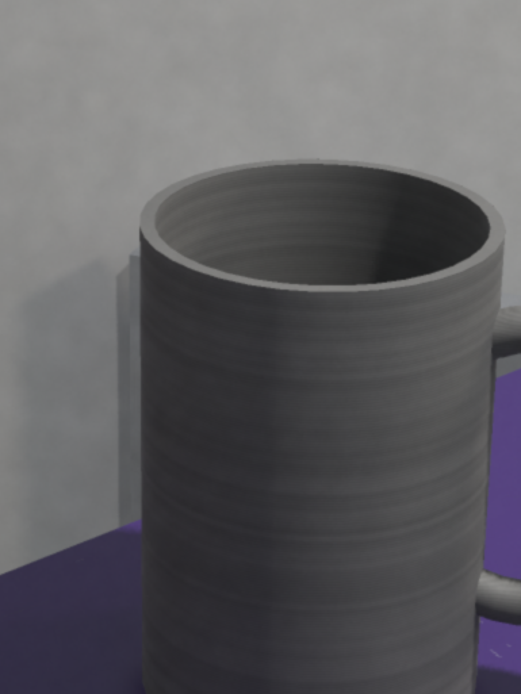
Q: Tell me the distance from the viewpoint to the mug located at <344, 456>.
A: about 497 mm
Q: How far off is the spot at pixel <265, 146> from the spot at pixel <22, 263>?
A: about 285 mm
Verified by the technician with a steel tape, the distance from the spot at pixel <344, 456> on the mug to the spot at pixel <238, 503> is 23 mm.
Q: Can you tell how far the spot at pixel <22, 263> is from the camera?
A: about 2511 mm
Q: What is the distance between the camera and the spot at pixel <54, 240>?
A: about 2507 mm
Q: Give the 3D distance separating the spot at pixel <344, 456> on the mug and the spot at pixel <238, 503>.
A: 23 mm
